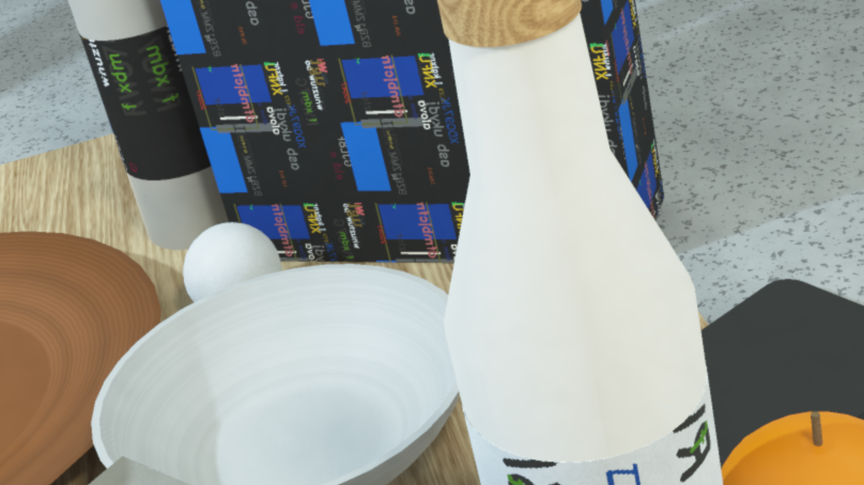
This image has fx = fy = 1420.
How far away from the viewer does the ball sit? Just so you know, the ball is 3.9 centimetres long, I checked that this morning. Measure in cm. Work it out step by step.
True size ≈ 3.9 cm (from the question)
Endpoints: (184, 271), (270, 240)
Apparent size = √((270 − 184)² + (271 − 240)²) = 91 px
Depth = focal length × true size / apparent size = 1420 × 3.9 / 91 = 60.9 cm
